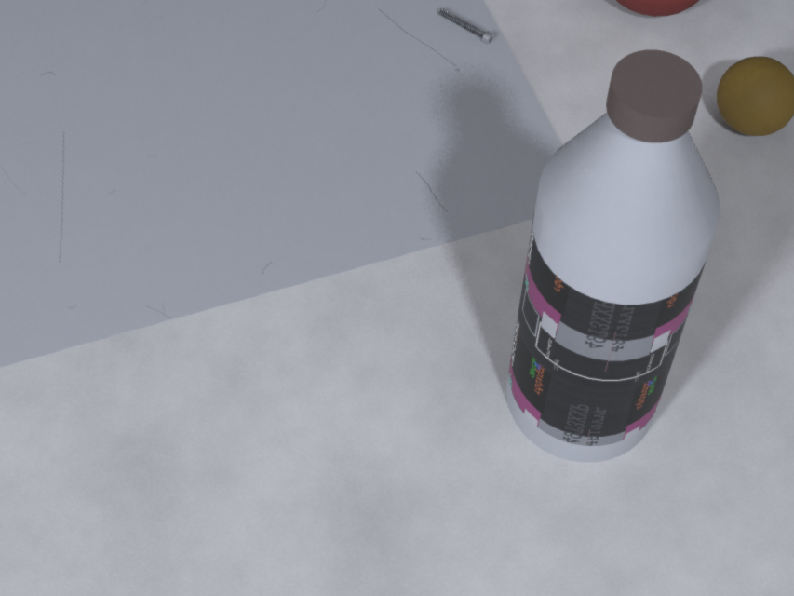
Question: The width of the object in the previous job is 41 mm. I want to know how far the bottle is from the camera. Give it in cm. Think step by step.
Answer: True size ≈ 6.4 cm
Edge pixels: (531, 228), (698, 282)
Size in the image = √((698 − 531)² + (282 − 228)²) = 176 px
Focal length ≈ 1470 px
Depth = focal length × true size / size in the image = 1470 × 6.4 / 176 = 53.5 cm
